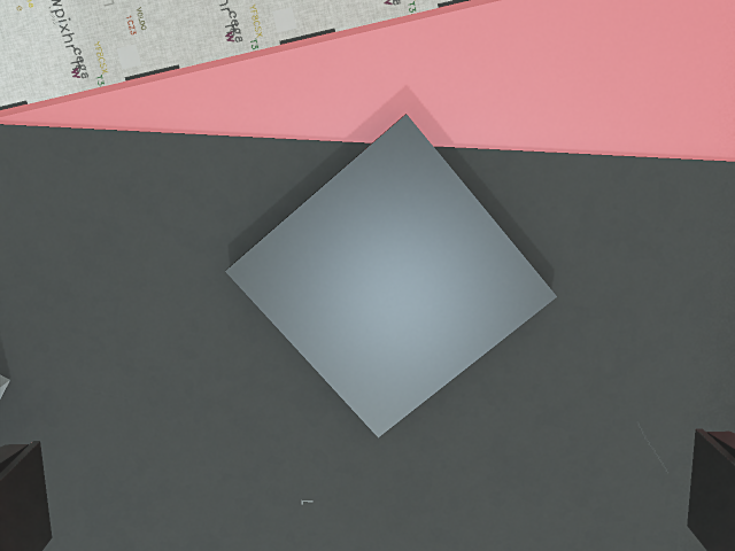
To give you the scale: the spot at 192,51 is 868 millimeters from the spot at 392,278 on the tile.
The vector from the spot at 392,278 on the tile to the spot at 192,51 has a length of 868 millimeters.
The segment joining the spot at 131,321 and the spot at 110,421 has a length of 32 millimeters.
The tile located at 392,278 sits 197 millimeters from the camera.
